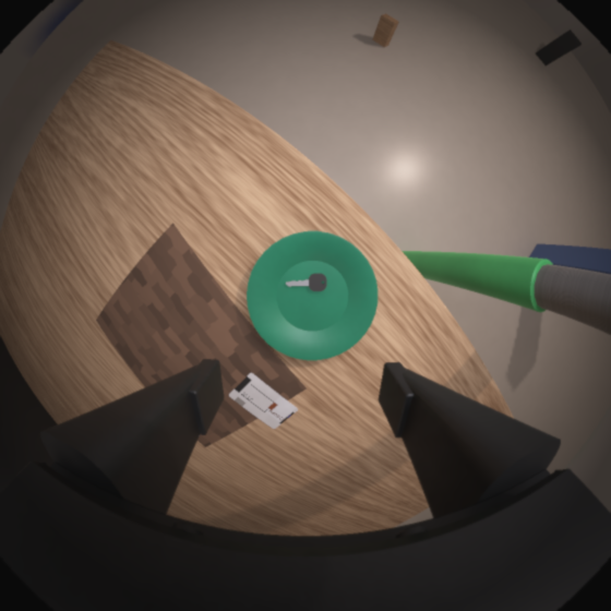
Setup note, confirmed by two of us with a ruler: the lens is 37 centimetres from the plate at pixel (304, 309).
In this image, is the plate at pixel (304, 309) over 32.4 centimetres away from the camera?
yes
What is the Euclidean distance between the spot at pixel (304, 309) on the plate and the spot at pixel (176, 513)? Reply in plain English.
Straight line: 81 centimetres.
